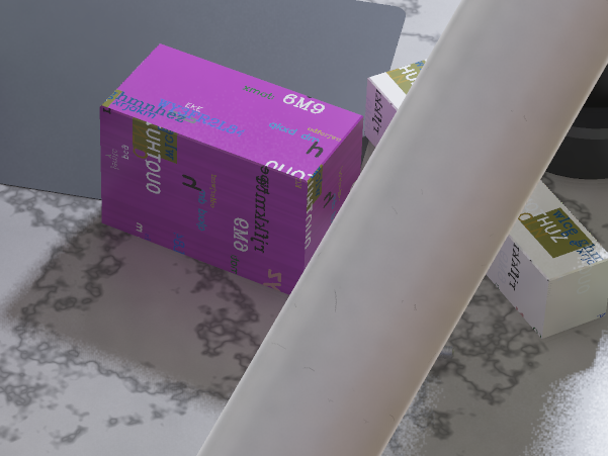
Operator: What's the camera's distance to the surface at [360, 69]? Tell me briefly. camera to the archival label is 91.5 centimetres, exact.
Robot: The depth of the surface at [360, 69] is 160.6 centimetres.
